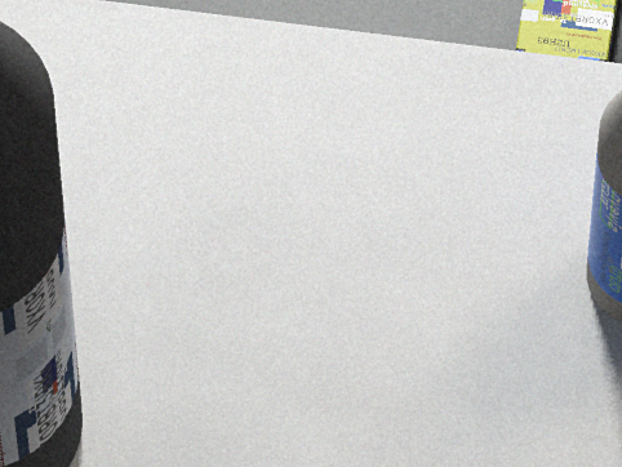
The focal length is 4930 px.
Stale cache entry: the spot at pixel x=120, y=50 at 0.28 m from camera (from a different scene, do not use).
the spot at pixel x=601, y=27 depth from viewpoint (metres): 2.55
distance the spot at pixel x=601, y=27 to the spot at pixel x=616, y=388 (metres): 0.63
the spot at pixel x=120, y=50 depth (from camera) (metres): 2.03
